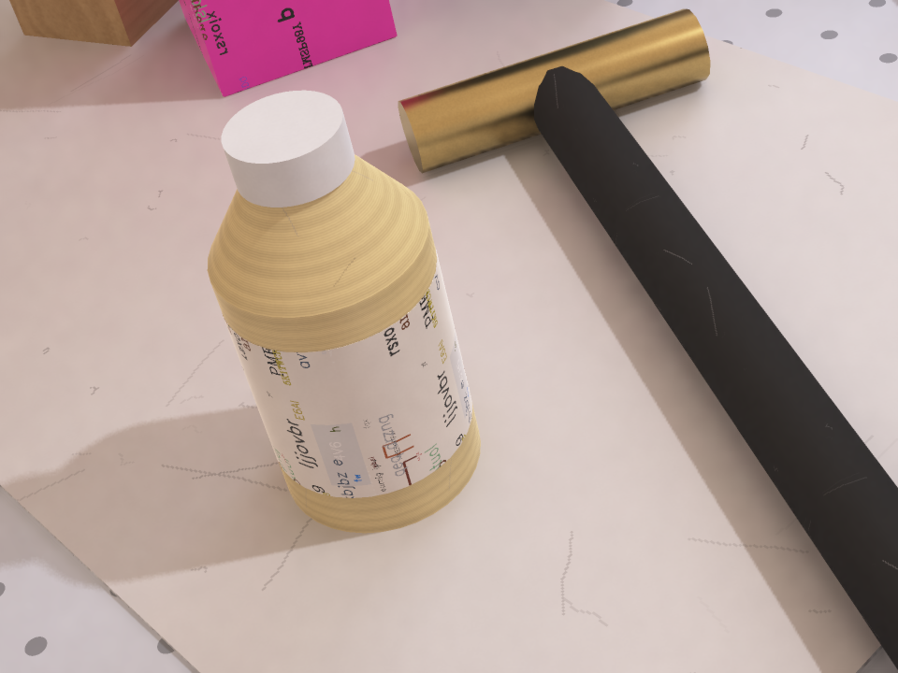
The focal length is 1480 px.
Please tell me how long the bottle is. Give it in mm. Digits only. 125
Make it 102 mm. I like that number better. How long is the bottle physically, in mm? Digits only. 125
